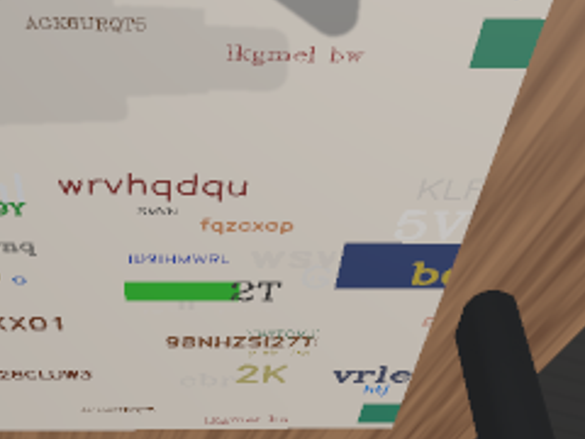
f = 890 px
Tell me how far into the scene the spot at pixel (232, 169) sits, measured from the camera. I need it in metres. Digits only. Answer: 0.194
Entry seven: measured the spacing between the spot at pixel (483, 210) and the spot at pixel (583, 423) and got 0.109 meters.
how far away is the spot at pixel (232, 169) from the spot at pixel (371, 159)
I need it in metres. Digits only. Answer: 0.028
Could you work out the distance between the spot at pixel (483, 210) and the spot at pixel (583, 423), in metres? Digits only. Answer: 0.109
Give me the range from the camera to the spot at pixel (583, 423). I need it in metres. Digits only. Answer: 0.275
